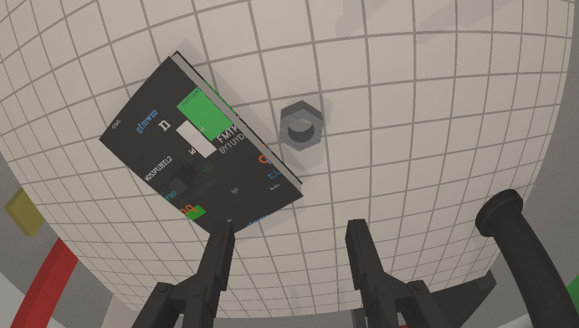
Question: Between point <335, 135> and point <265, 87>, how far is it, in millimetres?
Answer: 86

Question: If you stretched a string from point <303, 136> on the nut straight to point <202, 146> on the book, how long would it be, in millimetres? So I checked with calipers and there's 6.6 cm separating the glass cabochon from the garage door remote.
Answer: 98

